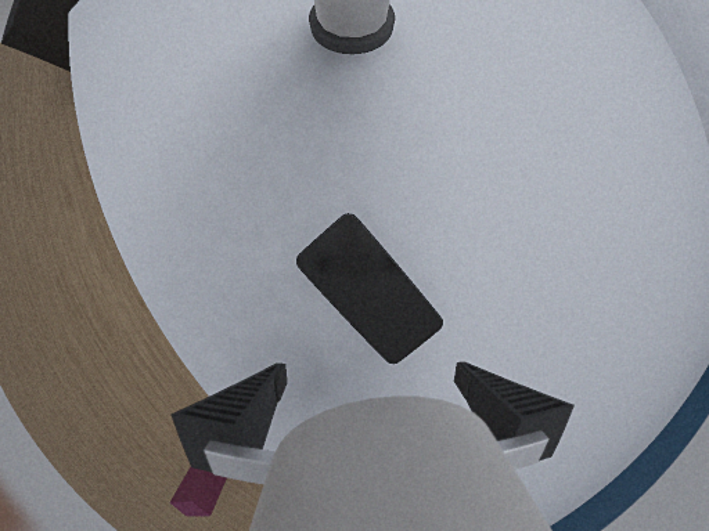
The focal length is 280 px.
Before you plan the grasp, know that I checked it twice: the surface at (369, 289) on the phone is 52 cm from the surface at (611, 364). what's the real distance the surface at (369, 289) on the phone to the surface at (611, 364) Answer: 52 cm
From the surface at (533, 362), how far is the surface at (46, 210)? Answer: about 250 cm
